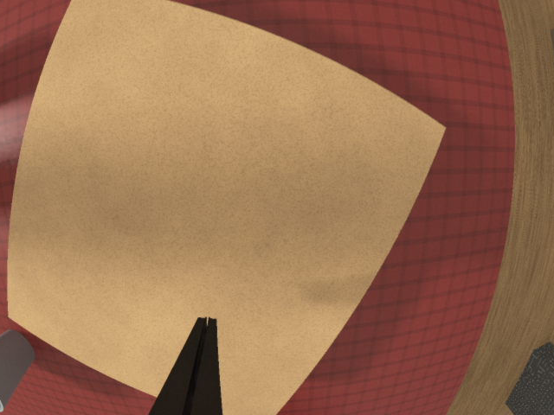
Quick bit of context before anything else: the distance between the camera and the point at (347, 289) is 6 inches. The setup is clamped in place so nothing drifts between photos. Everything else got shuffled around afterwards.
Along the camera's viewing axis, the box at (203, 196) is 5 inches out.
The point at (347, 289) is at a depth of 6 inches.
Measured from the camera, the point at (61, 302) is 6 inches away.
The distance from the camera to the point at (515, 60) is 39 inches.
